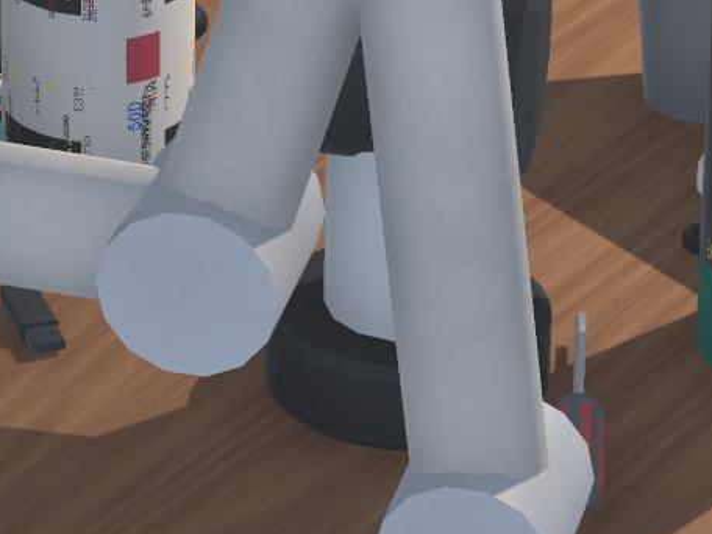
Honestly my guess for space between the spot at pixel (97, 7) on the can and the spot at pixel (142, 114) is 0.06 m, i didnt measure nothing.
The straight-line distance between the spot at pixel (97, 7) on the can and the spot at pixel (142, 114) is 0.05 m.
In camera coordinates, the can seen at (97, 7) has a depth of 2.65 m.
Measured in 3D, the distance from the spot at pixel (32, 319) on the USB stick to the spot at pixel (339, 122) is 0.17 m.
